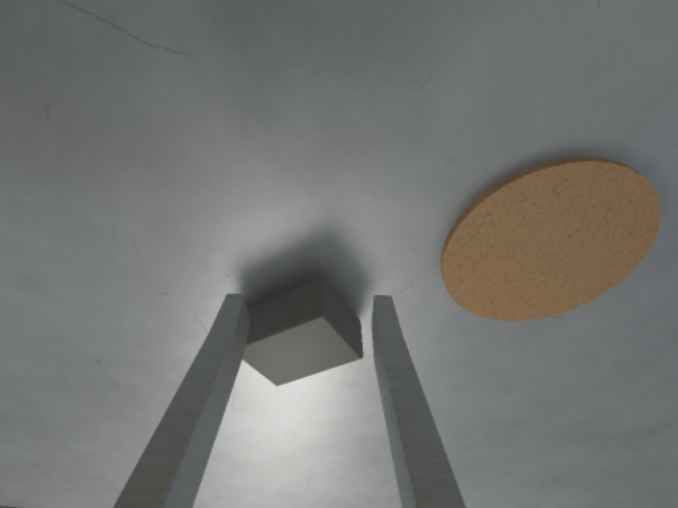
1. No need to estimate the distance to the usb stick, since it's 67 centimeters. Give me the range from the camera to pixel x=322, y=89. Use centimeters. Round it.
13 centimeters, roughly.
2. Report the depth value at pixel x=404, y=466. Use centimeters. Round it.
The depth is 9 centimeters.
